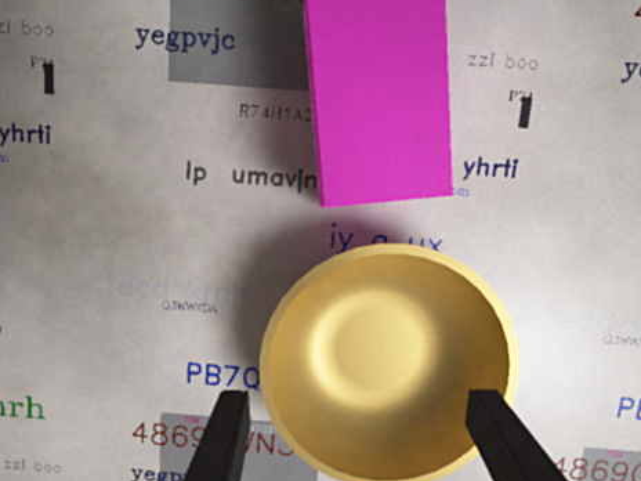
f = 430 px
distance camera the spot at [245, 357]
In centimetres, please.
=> The spot at [245, 357] has a depth from the camera of 15.9 centimetres.
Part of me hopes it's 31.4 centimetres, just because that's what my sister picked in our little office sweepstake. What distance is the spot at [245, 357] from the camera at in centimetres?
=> The spot at [245, 357] has a depth from the camera of 15.9 centimetres.
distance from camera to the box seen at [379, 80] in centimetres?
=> The box seen at [379, 80] has a depth from the camera of 11.6 centimetres.
